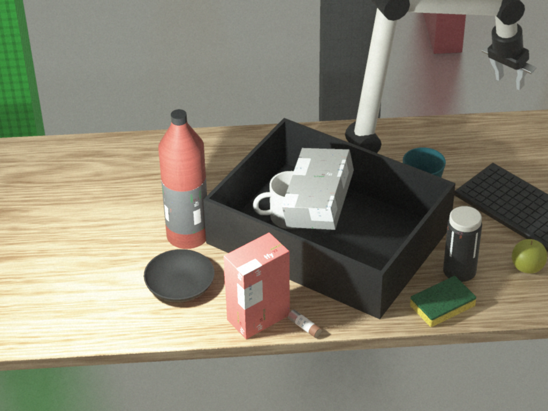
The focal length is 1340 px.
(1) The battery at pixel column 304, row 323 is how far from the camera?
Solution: Approximately 2.52 meters.
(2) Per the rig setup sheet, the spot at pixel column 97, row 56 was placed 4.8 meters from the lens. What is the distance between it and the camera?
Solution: 4.8 meters.
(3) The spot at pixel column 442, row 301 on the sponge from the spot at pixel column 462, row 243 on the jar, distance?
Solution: Approximately 0.12 meters.
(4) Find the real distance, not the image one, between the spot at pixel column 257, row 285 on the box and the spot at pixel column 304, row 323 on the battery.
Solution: Approximately 0.14 meters.
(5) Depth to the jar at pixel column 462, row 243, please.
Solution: Approximately 2.55 meters.
